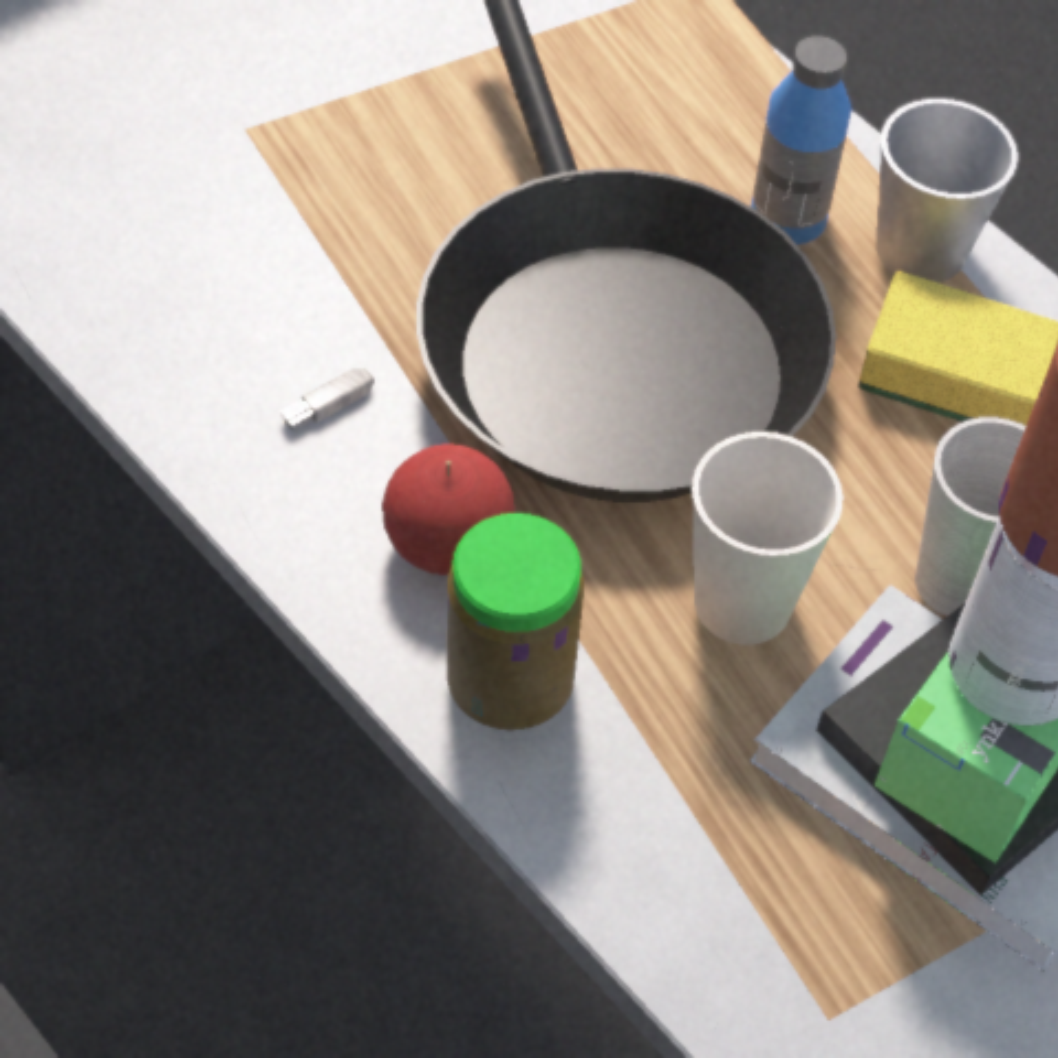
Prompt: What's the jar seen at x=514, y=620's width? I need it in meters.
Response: 0.064 m

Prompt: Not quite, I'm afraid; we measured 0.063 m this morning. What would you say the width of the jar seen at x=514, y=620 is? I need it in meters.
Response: 0.063 m

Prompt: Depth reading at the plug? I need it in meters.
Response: 1.147 m

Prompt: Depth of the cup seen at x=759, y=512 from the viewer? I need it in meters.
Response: 1.091 m

